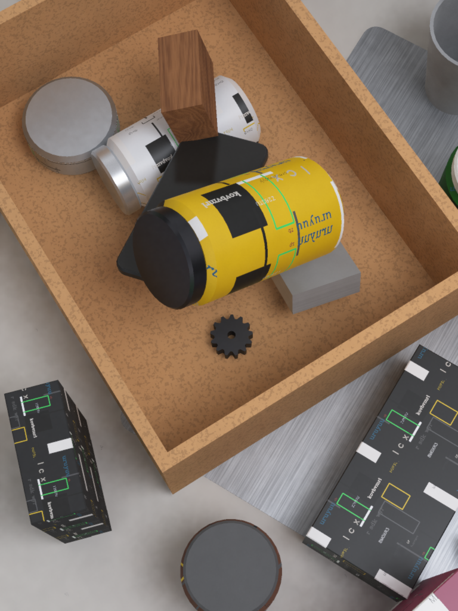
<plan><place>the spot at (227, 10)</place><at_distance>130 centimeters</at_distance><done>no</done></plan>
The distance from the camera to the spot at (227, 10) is 103.2 centimeters.
